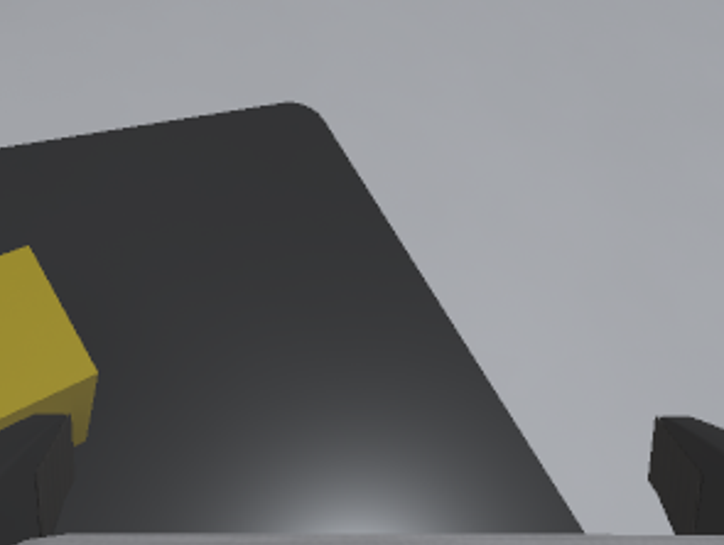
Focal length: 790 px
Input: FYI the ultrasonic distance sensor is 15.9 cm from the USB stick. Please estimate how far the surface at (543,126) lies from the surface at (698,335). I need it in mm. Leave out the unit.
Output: 116
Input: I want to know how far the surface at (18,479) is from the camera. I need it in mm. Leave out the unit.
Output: 117
